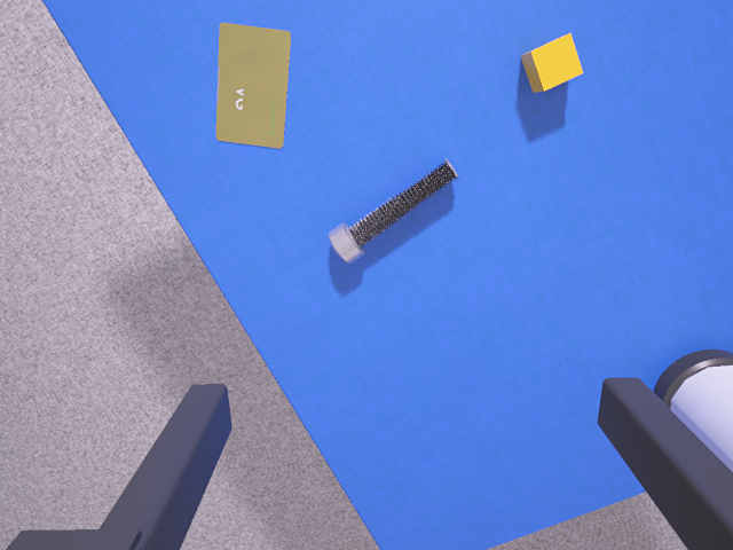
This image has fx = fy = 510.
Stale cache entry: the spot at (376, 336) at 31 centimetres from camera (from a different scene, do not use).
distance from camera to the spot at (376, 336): 45 centimetres
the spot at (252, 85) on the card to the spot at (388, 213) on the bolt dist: 14 centimetres
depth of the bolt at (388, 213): 40 centimetres
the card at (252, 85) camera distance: 39 centimetres
